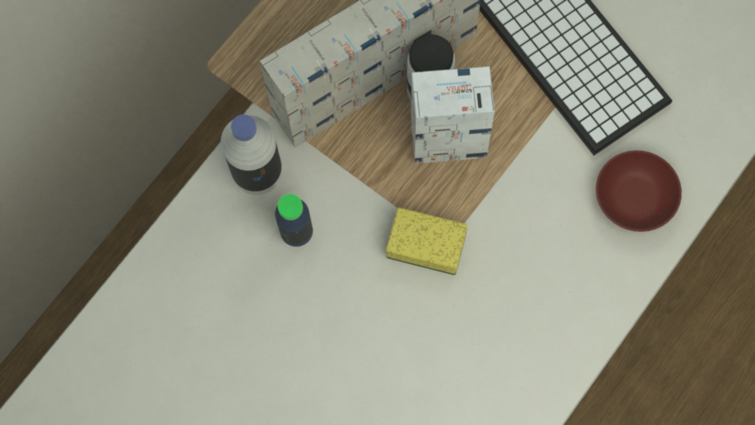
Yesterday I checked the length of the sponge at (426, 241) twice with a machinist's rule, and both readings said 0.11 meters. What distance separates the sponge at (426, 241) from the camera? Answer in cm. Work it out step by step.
Actual size ≈ 11.0 cm, as given
Edges: (390, 232), (462, 250)
Size in pixels = √((462 − 390)² + (250 − 232)²) = 74 px
Focal length ≈ 1390 px
Distance from the camera = focal length × actual size ÷ size in pixels = 1390 × 11.0 ÷ 74 = 206.6 cm
